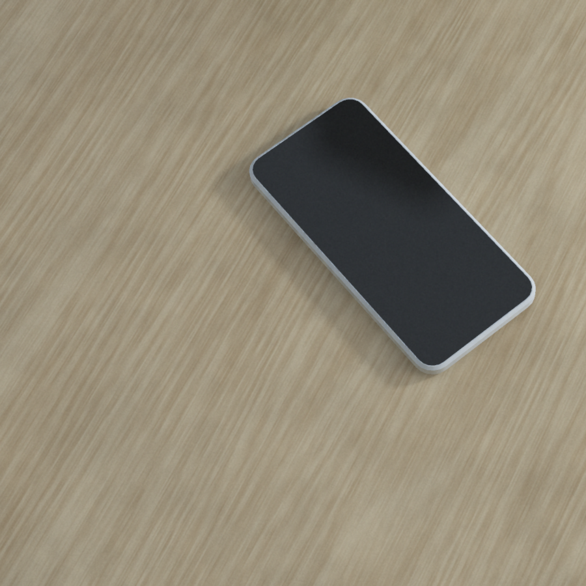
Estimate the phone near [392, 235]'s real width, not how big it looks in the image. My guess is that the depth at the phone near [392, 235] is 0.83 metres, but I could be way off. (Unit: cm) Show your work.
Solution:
Depth ~ 80.5 cm
Edges: (338, 280), (443, 186)
Size in the image = sqrt((443 - 338)**2 + (280 - 186)**2) = 141 px
Focal length ~ 1560 px
Physical size = depth * size in the image / focal length = 80.5 * 141 / 1560 = 7.3 cm
